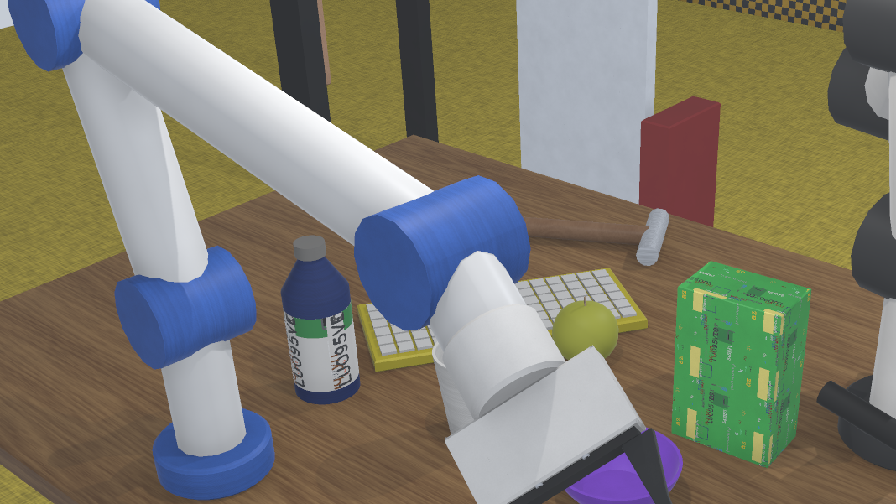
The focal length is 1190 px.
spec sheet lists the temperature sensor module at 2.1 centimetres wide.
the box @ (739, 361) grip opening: 11.5 centimetres.
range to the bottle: 114.7 centimetres.
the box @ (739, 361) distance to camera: 105 centimetres.
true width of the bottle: 6.4 centimetres.
